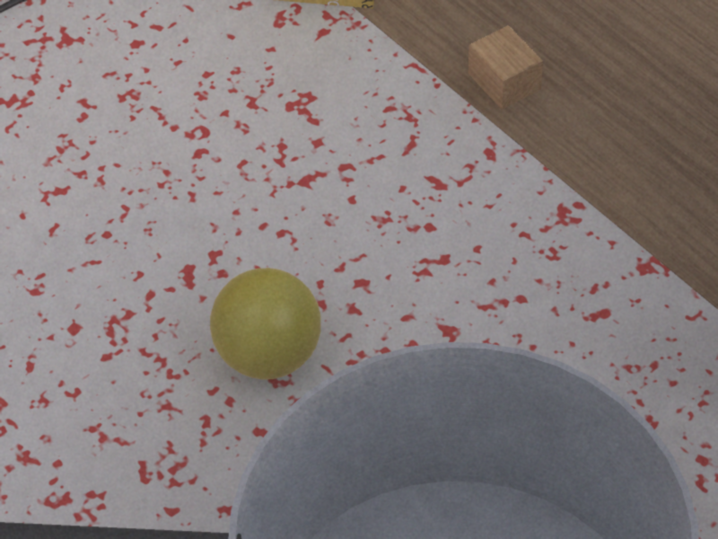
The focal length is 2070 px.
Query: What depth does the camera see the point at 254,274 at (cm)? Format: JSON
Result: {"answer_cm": 104.2}
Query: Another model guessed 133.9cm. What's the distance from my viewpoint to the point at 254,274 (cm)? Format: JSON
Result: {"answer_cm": 104.2}
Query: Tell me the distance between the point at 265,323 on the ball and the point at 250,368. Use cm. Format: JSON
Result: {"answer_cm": 2.7}
